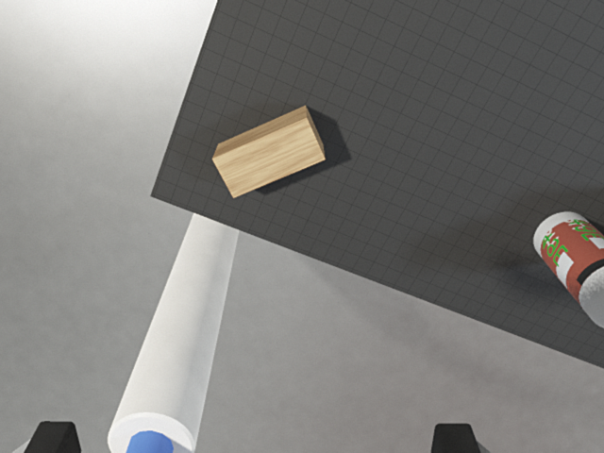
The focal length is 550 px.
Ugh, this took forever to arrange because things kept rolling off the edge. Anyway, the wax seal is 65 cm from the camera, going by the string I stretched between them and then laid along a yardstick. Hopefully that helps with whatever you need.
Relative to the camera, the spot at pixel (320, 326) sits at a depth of 149 cm.
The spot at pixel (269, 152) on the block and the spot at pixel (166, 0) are 85.9 cm apart.
